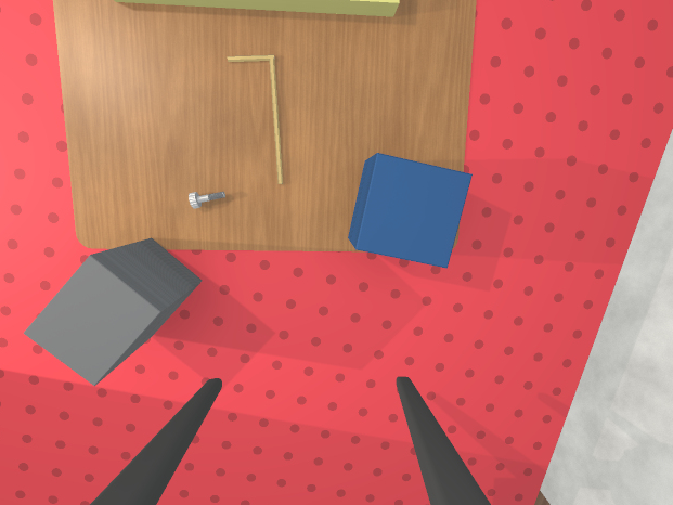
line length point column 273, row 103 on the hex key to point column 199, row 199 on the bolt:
2.8 inches
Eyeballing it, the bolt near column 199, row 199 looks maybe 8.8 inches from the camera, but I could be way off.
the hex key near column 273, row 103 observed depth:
8.3 inches
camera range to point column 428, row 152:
8.7 inches
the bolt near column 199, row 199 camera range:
8.4 inches
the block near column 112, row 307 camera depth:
6.5 inches
